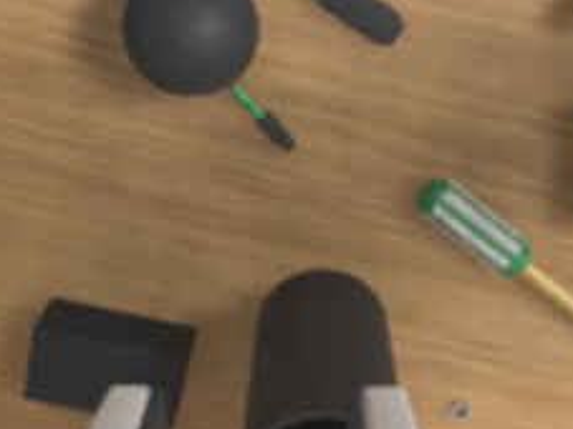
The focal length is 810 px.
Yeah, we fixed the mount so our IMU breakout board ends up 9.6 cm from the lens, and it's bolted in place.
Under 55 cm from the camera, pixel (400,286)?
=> yes
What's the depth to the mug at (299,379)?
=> The distance from the camera to the mug at (299,379) is 31.8 cm.
